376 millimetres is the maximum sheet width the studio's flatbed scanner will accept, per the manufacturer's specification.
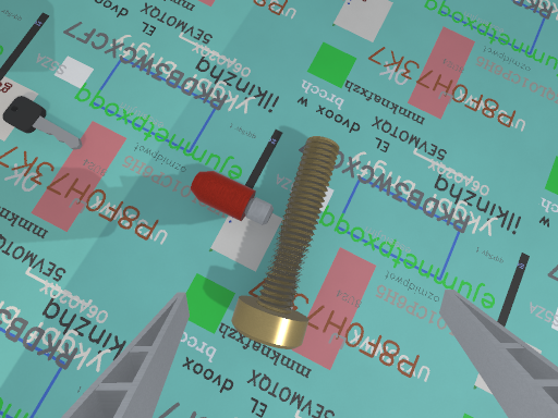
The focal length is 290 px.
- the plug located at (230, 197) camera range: 157 millimetres
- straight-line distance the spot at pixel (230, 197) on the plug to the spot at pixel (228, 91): 76 millimetres
